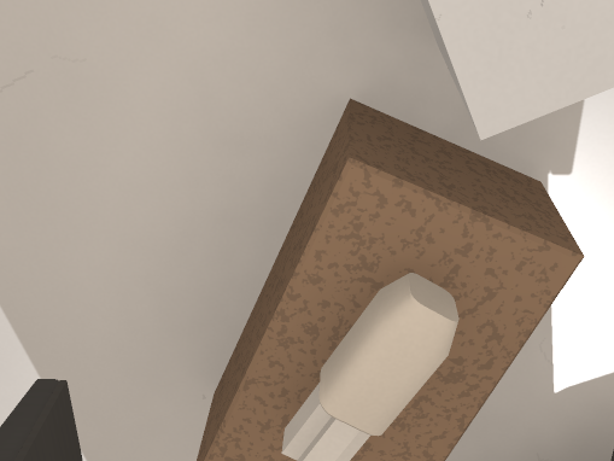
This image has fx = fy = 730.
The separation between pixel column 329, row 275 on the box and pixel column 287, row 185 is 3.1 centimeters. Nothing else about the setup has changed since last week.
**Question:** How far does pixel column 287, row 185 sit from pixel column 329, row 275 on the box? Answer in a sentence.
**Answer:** The answer is 3.1 centimeters.

